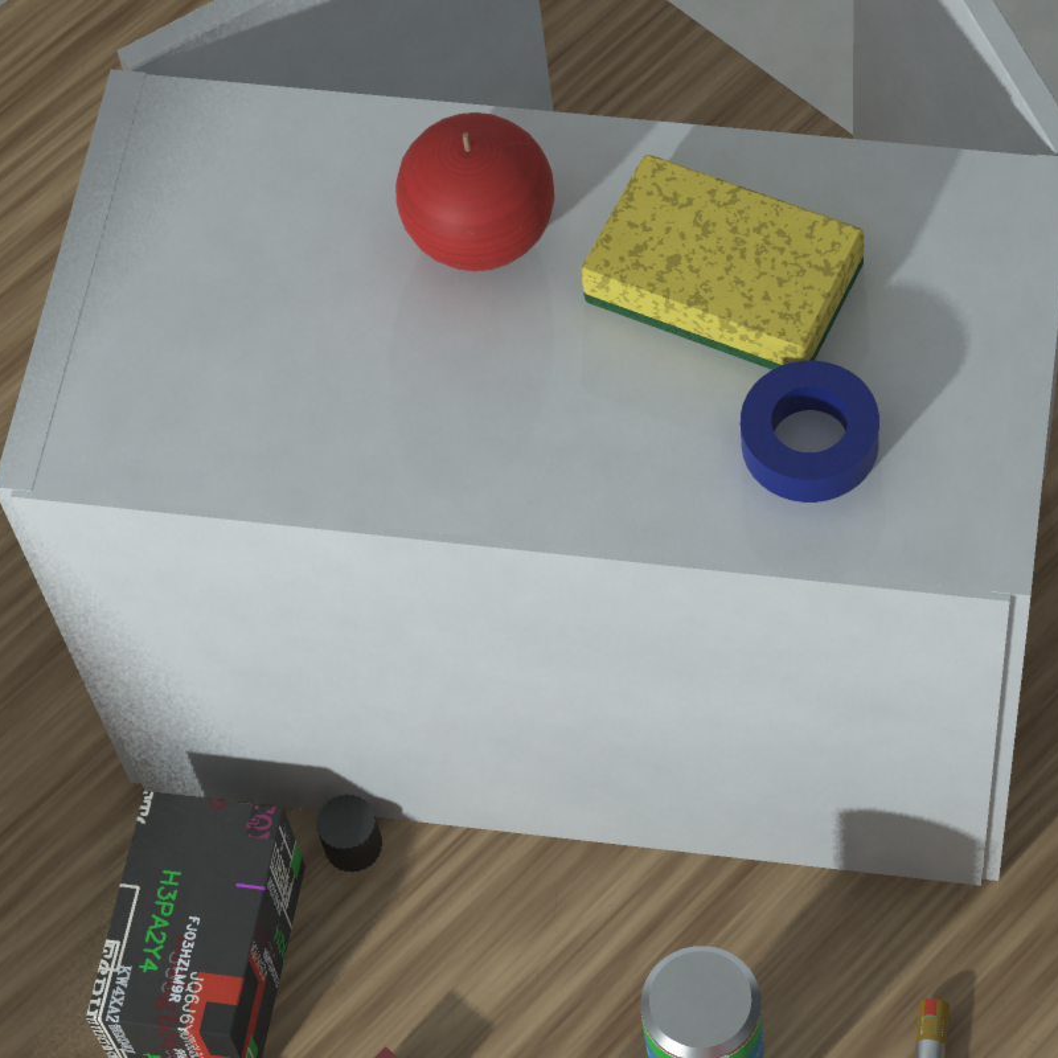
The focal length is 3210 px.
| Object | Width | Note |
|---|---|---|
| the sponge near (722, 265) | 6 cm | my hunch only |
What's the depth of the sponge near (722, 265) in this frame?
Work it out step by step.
True span: about 7.2 cm
Endpoints: (694, 341), (749, 190)
Span in pixels = sqrt((749 - 694)^2 + (341 - 190)^2) = 161 px
Depth = focal length * true span / span in pixels = 3210 * 7.2 / 161 = 143.6 cm
